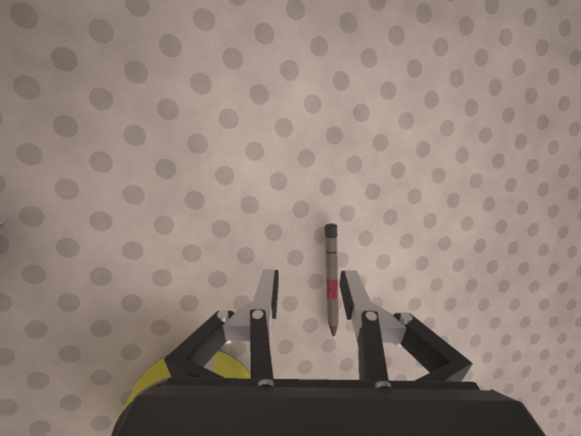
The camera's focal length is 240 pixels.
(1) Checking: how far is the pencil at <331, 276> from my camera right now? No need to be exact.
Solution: 18 centimeters
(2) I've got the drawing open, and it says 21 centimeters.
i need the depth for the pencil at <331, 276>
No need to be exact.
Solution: 21 centimeters
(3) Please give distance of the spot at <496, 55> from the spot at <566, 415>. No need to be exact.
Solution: 45 centimeters
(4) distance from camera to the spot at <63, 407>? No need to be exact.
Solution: 19 centimeters
